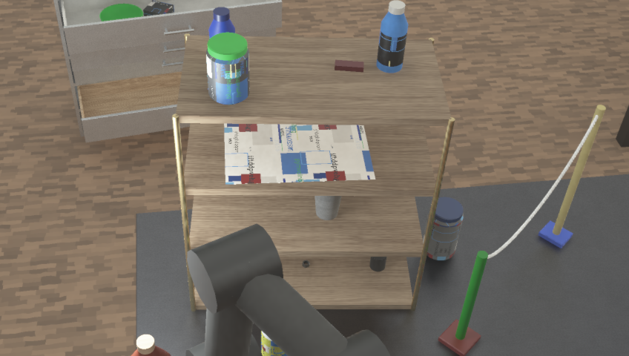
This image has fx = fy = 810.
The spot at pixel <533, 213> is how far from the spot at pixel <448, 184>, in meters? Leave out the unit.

1.37

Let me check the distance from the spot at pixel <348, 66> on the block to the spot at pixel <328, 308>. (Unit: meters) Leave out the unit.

0.58

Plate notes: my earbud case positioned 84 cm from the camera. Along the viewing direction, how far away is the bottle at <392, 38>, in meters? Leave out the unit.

1.52

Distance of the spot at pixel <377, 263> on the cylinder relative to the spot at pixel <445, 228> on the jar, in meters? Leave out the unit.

0.18

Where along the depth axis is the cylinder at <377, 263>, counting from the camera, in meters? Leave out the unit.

1.89

